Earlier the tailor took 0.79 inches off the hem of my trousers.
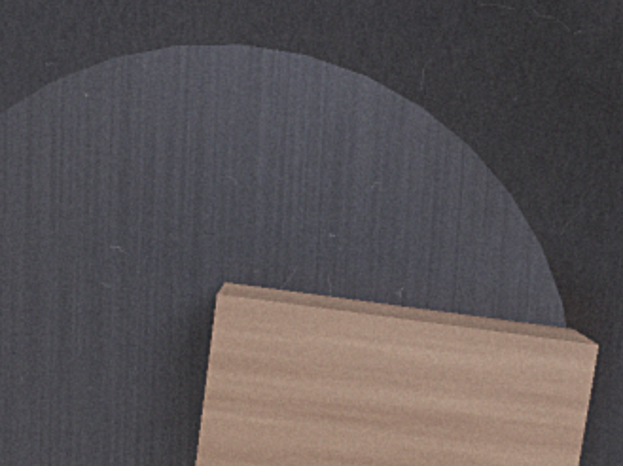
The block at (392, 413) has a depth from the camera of 7.6 inches.
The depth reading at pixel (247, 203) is 8.2 inches.
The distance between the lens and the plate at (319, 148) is 8.2 inches.
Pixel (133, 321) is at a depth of 8.3 inches.
